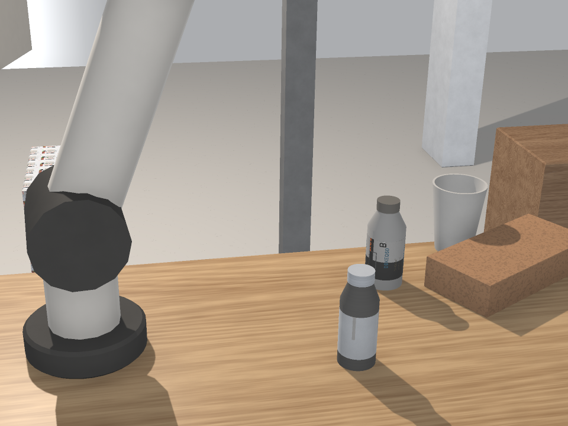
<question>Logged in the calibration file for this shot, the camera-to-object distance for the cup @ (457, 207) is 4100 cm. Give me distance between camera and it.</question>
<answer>I think there's been a mix-up: it looks like 117.8 cm, not 4100 cm.</answer>
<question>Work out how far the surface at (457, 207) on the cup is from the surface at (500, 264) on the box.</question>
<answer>11.7 cm.</answer>
